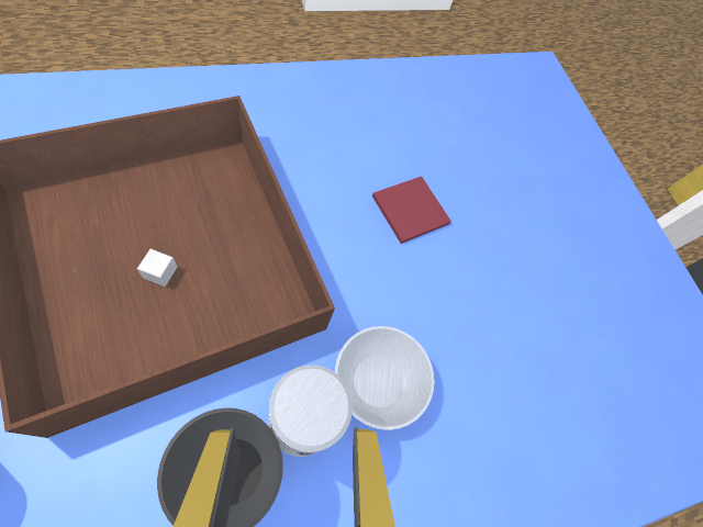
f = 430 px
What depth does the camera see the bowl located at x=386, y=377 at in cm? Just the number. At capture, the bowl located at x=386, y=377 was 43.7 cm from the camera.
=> 43.7
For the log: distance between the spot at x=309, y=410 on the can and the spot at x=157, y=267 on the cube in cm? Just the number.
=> 21.9
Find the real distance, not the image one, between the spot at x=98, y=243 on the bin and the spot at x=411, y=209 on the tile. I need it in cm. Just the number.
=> 34.7
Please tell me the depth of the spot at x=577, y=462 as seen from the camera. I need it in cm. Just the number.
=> 43.7
